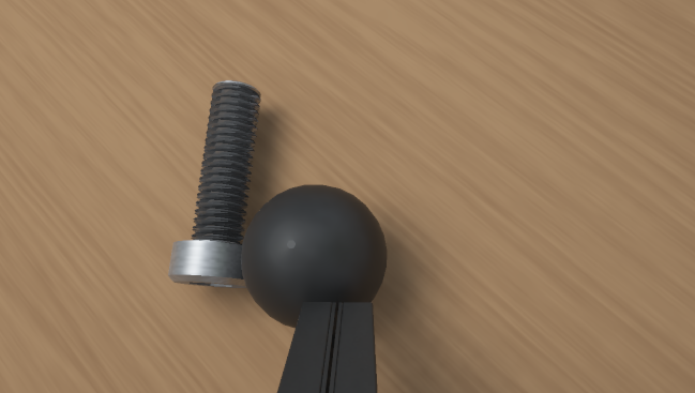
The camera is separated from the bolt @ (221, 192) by 15.3 centimeters.
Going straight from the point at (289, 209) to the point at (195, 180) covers 6.5 centimeters.
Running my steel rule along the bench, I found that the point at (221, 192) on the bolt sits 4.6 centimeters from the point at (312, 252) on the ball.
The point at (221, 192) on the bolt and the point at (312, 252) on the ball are 4.6 centimeters apart.
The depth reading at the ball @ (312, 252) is 12.3 centimeters.
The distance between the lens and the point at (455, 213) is 15.7 centimeters.
